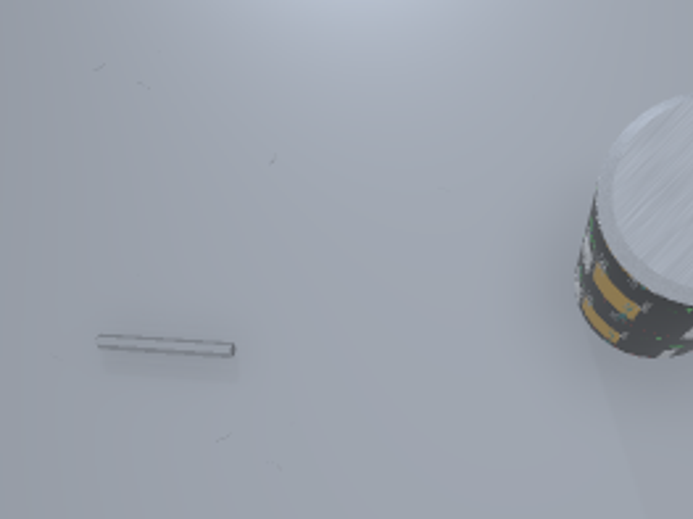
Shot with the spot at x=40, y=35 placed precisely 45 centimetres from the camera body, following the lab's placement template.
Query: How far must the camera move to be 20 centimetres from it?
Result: 25 centimetres
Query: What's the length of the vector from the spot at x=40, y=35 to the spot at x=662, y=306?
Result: 36.1 centimetres
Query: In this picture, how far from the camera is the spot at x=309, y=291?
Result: 37.9 centimetres
